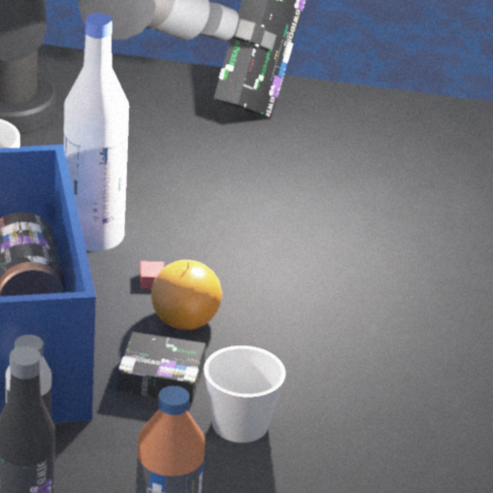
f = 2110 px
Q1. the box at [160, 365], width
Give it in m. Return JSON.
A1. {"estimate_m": 0.09}

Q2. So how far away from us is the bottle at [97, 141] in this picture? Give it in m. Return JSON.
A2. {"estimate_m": 2.5}

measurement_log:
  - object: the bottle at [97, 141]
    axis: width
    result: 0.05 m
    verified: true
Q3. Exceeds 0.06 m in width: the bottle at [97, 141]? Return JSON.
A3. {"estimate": false}

